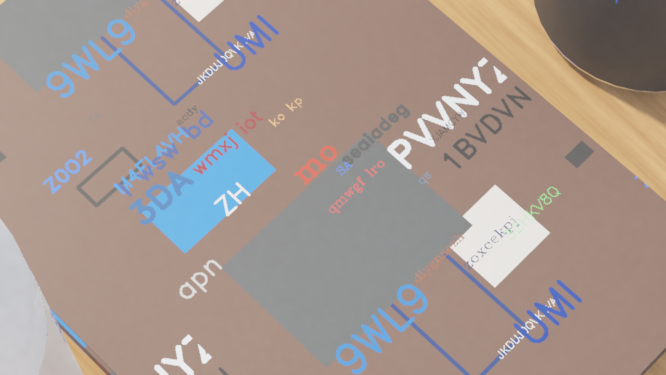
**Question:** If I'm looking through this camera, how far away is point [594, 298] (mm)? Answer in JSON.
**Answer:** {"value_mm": 509}

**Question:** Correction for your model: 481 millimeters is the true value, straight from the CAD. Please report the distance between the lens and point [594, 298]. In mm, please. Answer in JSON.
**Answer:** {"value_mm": 481}

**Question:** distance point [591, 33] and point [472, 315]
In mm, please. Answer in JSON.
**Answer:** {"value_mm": 88}

